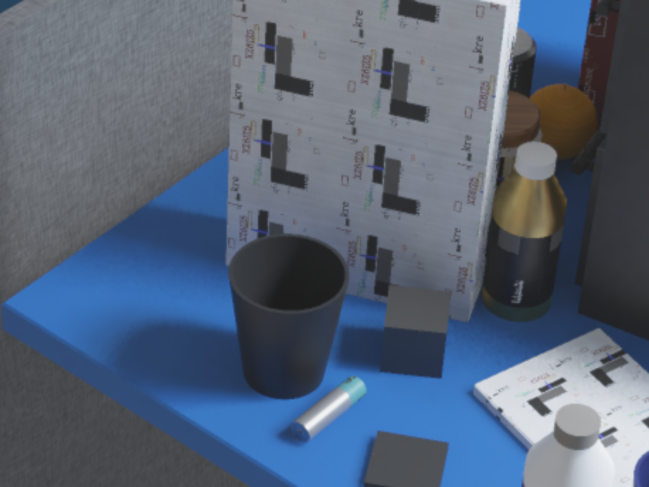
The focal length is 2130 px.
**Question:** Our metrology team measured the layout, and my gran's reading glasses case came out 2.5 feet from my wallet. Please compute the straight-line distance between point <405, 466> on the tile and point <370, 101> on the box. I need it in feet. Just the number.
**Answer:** 0.9

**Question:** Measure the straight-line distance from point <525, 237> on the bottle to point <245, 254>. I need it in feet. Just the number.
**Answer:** 0.7

